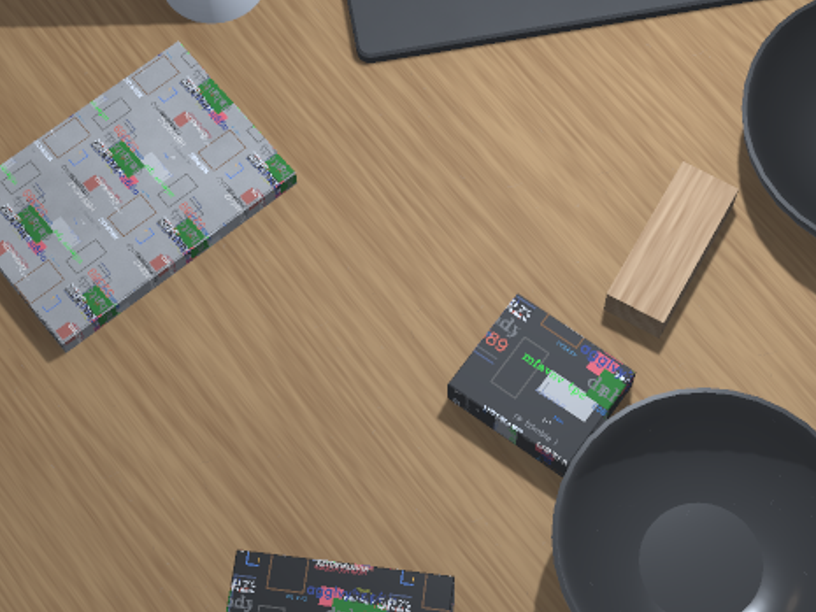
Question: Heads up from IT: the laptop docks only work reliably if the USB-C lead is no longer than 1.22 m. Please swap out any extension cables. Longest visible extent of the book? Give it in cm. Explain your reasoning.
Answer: Depth ≈ 130.2 cm
Endpoints: (6, 278), (238, 107)
Apparent size = √((238 - 6)² + (278 - 107)²) = 288 px
Focal length ≈ 1990 px
Physical size = depth · apparent size / focal length = 130.2 · 288 / 1990 = 18.8 cm
